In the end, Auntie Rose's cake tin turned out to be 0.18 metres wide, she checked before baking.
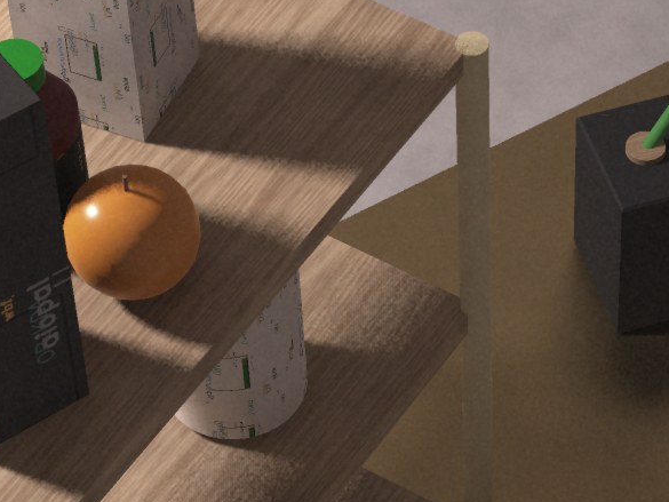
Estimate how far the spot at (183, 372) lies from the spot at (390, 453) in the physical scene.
Close to 0.56 metres.

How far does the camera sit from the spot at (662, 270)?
Maybe 2.22 metres.

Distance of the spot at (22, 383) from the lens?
It's roughly 1.61 metres from the lens.

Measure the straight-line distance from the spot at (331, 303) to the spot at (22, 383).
Roughly 0.4 metres in a straight line.

